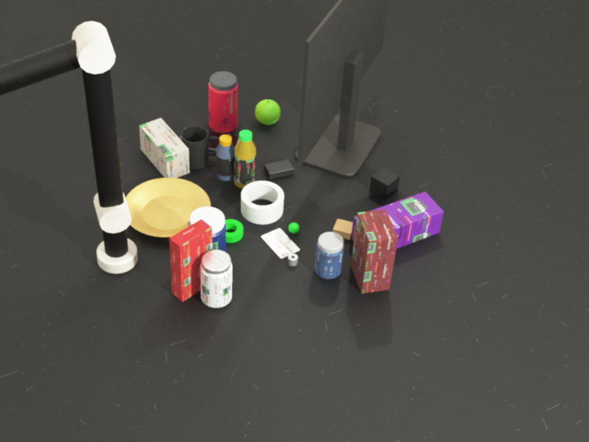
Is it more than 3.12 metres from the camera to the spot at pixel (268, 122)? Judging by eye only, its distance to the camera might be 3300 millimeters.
no
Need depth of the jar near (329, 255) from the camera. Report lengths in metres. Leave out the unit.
2.17
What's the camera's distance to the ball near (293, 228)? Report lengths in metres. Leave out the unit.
2.31
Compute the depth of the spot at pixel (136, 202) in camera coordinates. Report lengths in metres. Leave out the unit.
2.37
